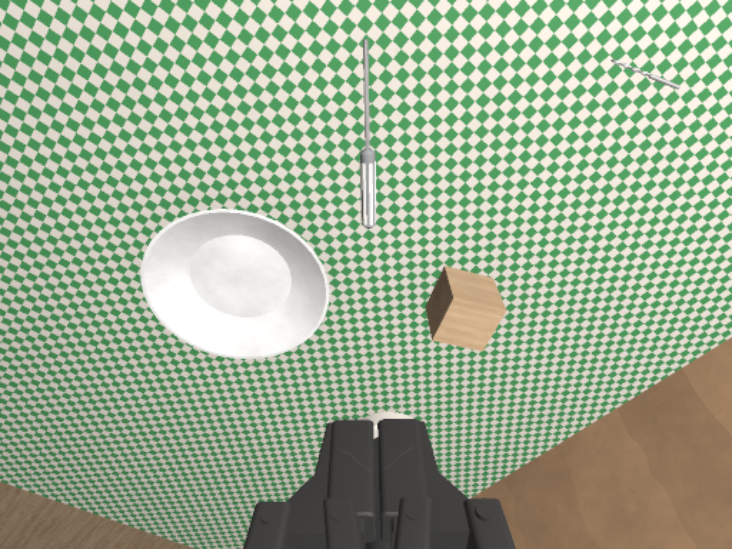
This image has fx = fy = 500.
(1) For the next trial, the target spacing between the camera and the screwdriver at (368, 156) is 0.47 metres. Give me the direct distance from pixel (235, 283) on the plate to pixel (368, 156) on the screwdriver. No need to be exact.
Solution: About 0.18 metres.
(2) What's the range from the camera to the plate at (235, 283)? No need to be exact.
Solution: About 0.46 metres.
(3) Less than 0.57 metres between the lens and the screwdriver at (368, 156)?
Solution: Yes.
